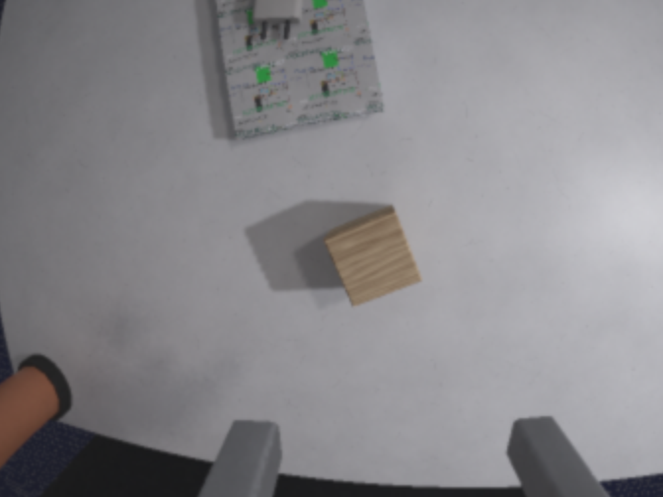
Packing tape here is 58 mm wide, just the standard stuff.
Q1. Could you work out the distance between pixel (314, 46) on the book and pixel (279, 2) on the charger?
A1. Approximately 47 mm

